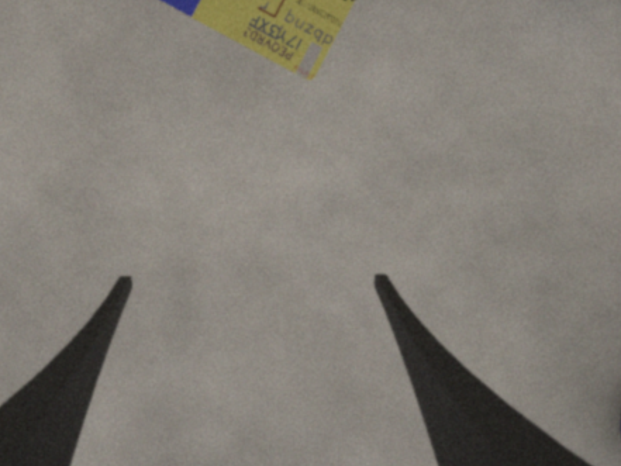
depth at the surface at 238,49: 8 in
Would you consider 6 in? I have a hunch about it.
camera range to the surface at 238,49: 8 in
